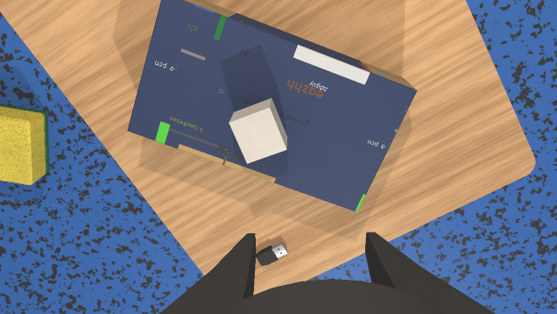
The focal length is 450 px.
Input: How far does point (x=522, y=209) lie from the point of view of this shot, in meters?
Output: Approximately 0.438 m.
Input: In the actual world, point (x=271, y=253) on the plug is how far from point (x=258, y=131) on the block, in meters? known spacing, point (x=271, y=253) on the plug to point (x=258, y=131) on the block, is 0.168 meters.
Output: 0.168 m.
